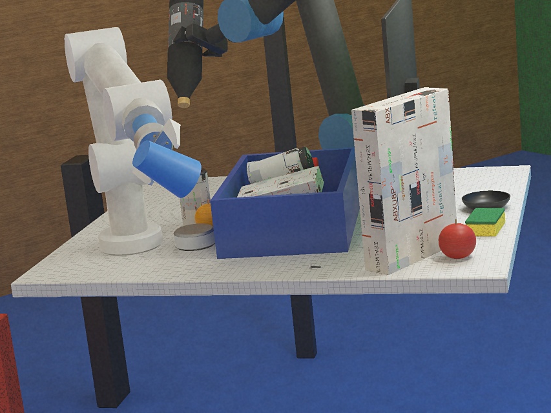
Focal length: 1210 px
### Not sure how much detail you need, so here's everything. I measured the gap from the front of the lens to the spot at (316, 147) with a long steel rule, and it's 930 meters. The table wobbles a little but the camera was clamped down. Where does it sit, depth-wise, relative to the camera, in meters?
930 meters can't be right. It looks like about 5.82 meters.

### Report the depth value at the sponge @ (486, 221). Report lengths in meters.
2.34 meters.

